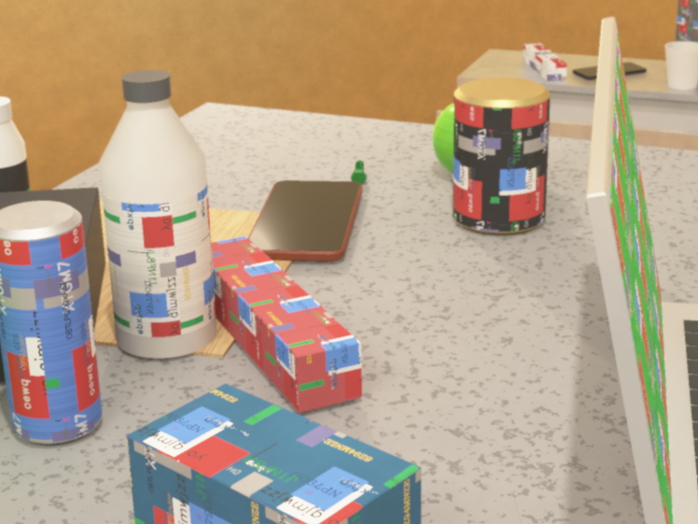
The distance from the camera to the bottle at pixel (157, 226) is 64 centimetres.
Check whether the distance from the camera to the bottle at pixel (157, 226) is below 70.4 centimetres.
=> Yes.
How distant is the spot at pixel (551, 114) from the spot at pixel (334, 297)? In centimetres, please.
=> 161 centimetres.
